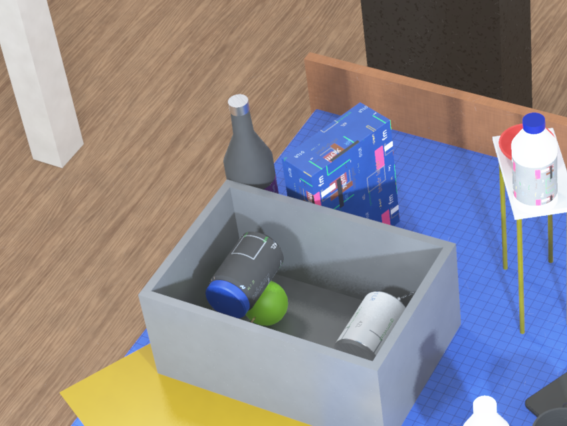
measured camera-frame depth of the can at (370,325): 2.49 m
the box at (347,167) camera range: 2.59 m
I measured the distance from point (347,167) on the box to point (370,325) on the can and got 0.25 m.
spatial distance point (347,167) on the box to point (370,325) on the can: 0.25 m
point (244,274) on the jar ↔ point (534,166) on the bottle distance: 0.47 m
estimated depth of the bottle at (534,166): 2.29 m
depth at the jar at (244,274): 2.49 m
